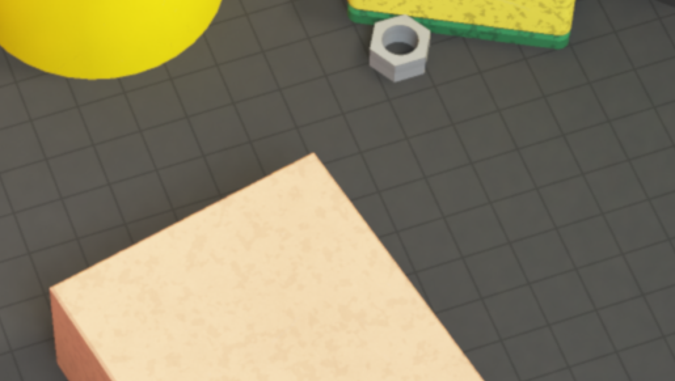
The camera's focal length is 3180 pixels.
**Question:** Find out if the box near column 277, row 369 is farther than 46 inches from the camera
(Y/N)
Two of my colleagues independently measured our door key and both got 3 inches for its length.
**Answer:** N.

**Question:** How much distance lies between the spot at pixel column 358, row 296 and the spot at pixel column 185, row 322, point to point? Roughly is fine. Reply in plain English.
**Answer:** Somewhere around 2 inches.

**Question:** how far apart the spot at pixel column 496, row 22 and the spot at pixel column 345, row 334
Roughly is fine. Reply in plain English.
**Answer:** About 5 inches apart.

